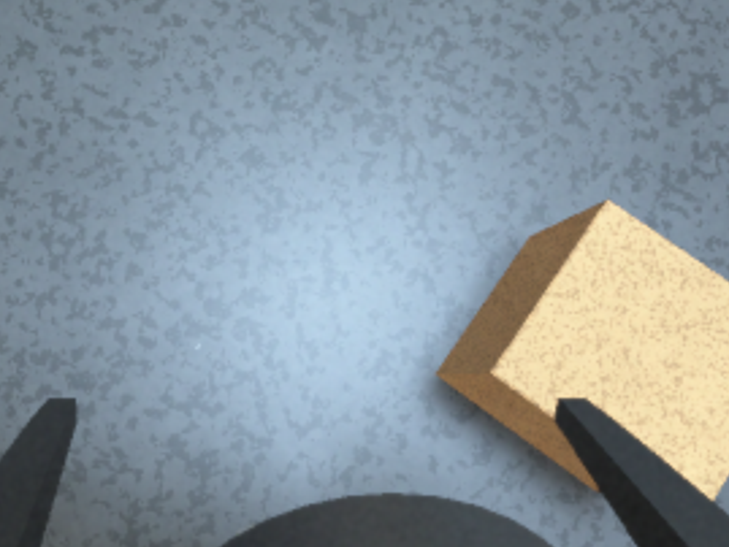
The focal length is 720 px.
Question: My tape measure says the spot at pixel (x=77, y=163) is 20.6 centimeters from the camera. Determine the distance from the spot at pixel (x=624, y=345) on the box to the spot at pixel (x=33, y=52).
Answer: I get 18.4 centimeters.

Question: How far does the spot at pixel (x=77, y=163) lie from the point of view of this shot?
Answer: The depth is 20.6 centimeters.

